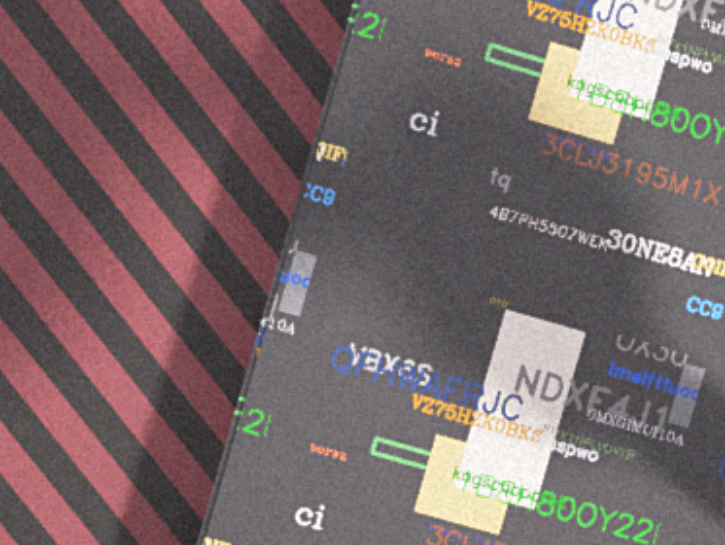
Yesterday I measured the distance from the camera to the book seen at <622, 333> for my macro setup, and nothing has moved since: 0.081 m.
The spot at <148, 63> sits 0.104 m from the camera.
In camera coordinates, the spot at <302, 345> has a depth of 0.082 m.
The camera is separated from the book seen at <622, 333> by 0.081 m.
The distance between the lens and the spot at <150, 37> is 0.104 m.
